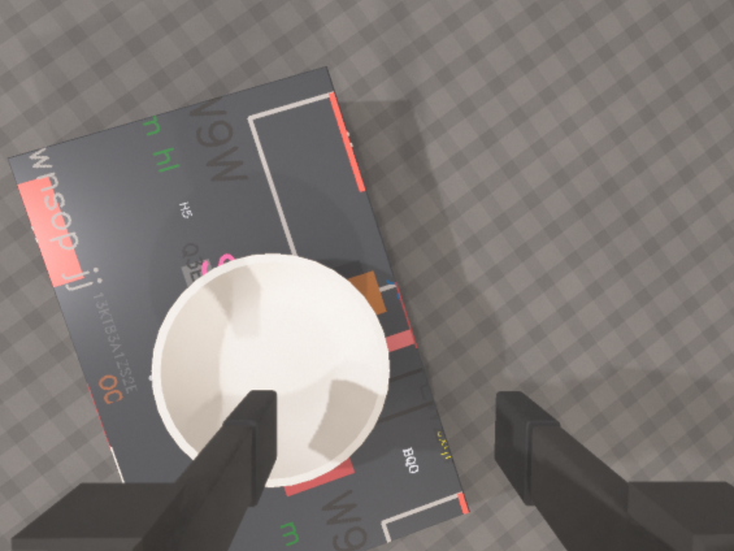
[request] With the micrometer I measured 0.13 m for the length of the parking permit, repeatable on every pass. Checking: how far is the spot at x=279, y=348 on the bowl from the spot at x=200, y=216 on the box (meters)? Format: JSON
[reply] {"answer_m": 0.064}
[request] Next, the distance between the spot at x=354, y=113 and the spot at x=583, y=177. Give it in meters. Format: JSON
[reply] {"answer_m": 0.127}
